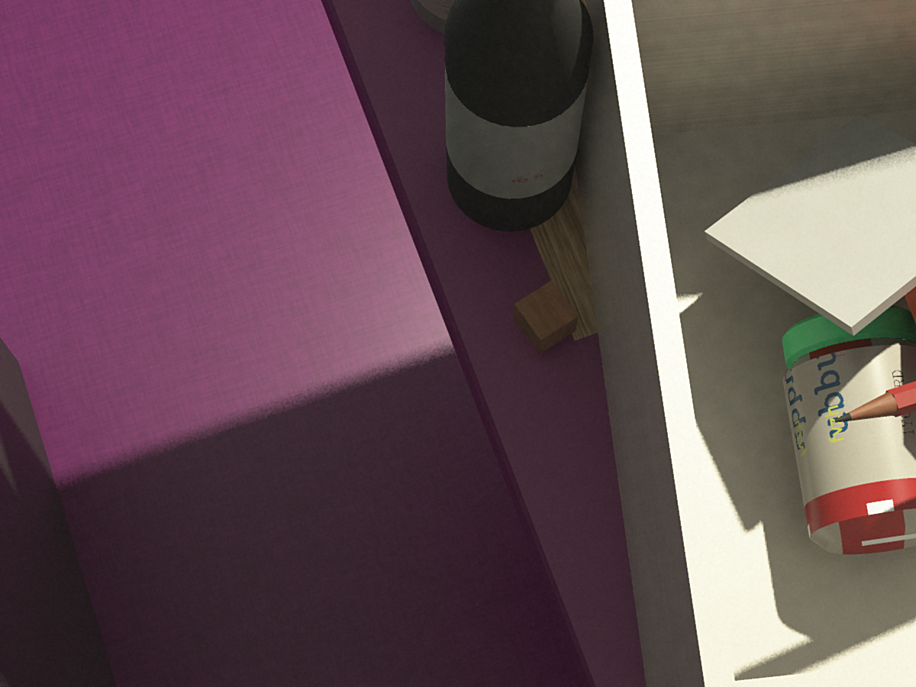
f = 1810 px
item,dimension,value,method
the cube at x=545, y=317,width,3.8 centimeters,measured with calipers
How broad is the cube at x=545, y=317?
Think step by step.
Actual span ≈ 3.8 cm (from the question)
Answer: 3.8 cm
